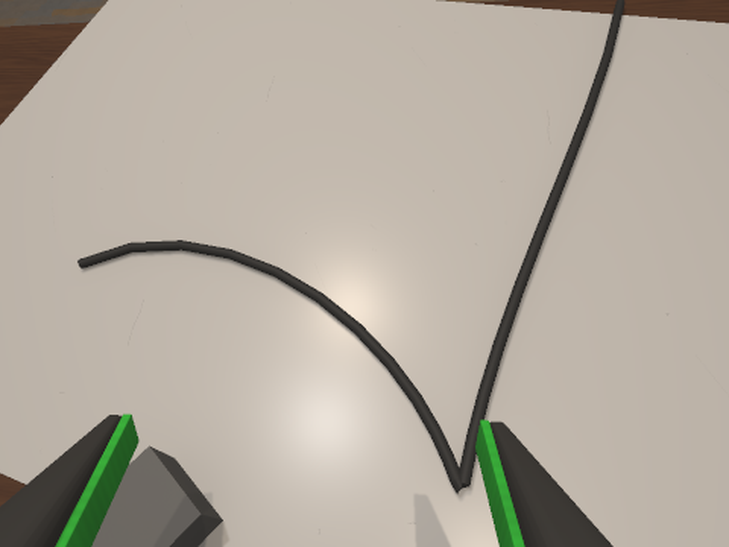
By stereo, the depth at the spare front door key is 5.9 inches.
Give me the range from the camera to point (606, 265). 10.7 inches
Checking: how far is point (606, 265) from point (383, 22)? 9.6 inches
